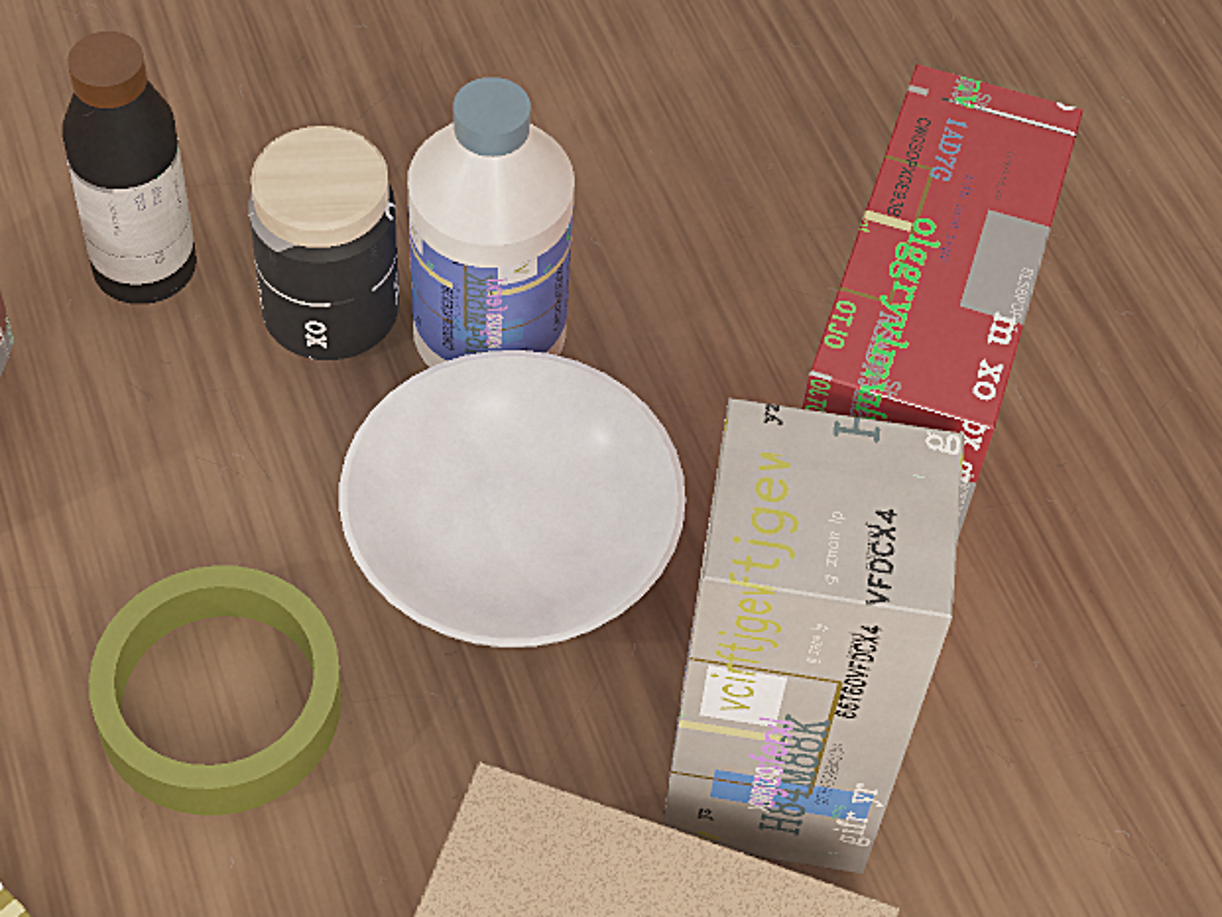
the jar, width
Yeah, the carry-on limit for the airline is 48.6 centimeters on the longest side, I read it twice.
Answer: approx. 5.8 centimeters
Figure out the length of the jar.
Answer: approx. 10.2 centimeters
